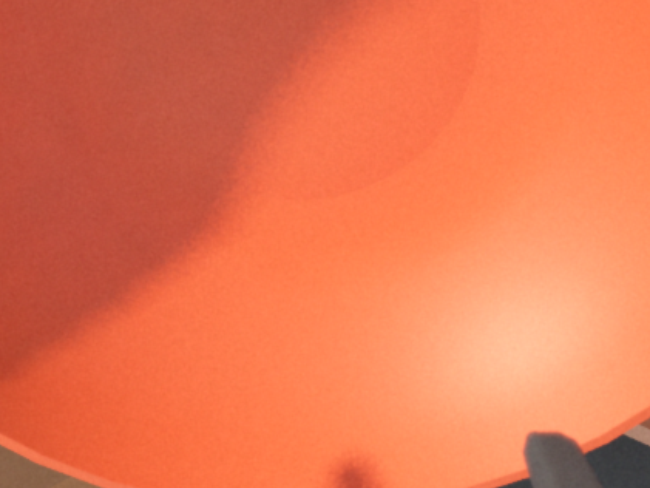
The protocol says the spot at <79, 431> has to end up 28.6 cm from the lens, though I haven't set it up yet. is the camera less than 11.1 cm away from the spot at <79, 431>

no

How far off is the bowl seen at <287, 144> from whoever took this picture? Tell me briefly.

The camera sees the bowl seen at <287, 144> at a depth of 17 cm.

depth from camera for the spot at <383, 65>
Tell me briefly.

The range from the camera to the spot at <383, 65> is 16 cm.

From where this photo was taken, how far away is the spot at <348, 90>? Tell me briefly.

The spot at <348, 90> has a depth from the camera of 16.3 cm.

